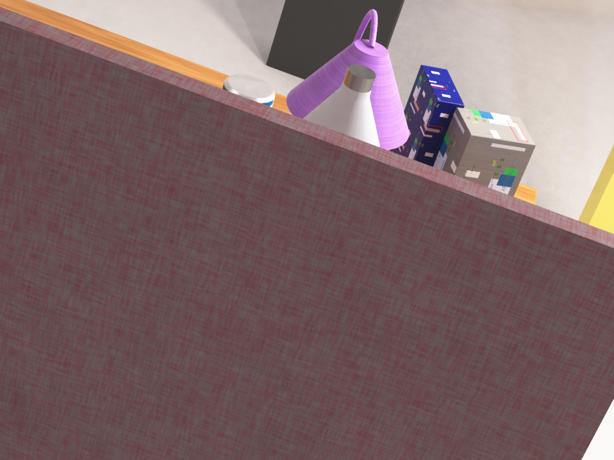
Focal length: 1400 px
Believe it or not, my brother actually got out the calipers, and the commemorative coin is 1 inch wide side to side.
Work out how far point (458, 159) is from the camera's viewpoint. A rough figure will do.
Roughly 68 inches.

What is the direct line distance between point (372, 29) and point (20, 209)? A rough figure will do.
Roughly 25 inches.

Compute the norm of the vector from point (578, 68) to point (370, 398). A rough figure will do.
Roughly 147 inches.

